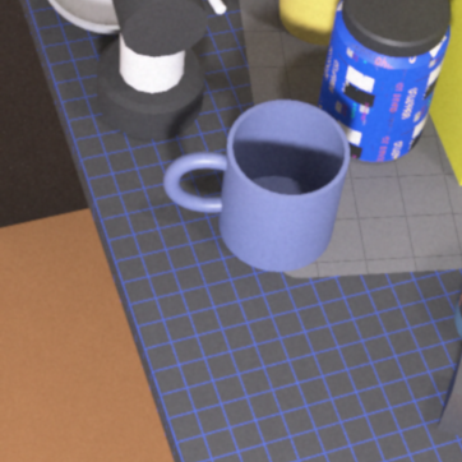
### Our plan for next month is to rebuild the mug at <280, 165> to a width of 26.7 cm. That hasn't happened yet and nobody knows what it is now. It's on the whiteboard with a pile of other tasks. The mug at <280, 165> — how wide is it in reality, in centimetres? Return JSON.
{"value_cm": 10.2}

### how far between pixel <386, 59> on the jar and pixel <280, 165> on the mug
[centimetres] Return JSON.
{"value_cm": 10.8}

